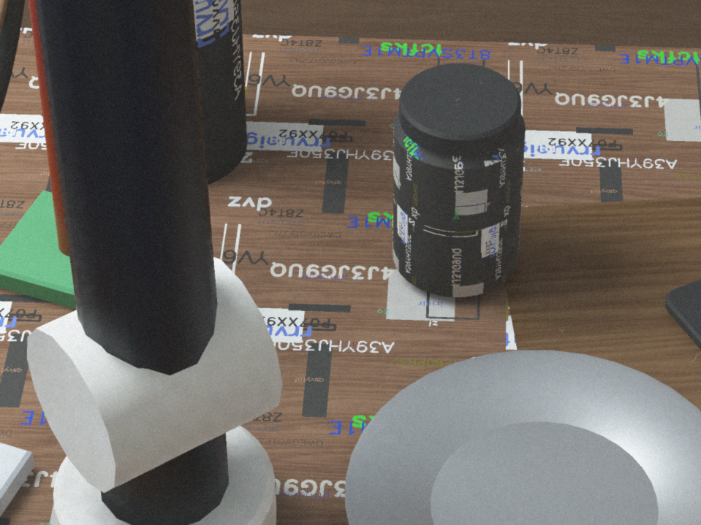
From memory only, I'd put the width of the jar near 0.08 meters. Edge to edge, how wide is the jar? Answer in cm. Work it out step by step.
Distance from the camera ≈ 128.3 cm
Opposite edges: (393, 179), (521, 180)
Size in the image = √((521 − 393)² + (180 − 179)²) = 128 px
Focal length ≈ 2320 px
Physical size = distance from the camera × size in the image ÷ focal length = 128.3 × 128 ÷ 2320 = 7.1 cm
